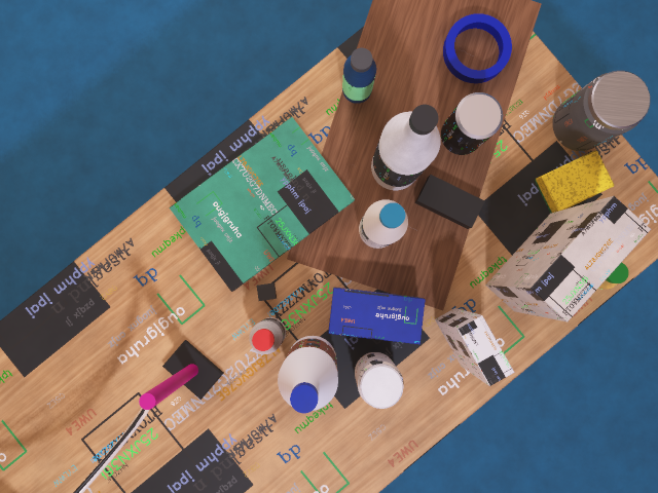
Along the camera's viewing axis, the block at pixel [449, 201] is 93.7 cm out.
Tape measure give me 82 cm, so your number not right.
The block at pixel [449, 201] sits 82 cm from the camera.
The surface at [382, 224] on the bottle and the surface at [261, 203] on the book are 23.4 cm apart.
